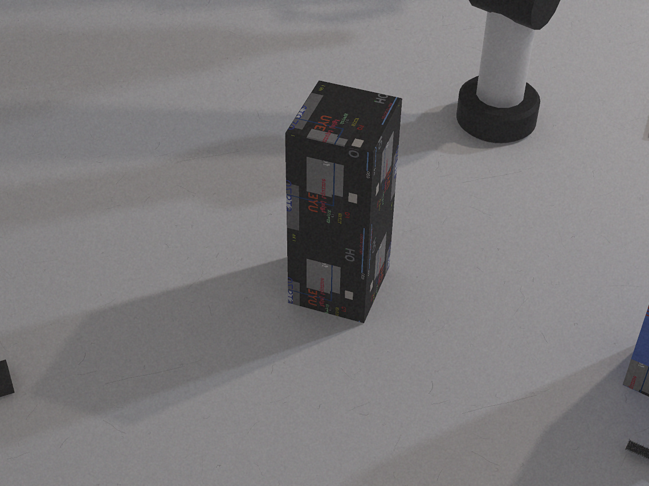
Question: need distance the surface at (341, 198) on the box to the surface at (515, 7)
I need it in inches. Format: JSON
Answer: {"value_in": 11.8}

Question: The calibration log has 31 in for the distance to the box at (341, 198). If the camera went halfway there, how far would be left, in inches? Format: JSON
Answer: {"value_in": 15.5}

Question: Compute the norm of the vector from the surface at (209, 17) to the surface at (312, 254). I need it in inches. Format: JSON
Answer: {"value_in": 19.4}

